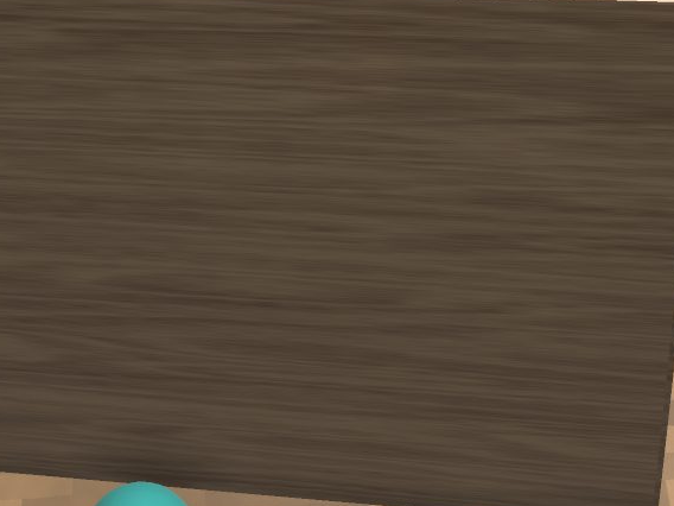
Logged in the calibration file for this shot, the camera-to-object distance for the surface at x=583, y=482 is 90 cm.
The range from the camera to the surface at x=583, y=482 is 90 cm.
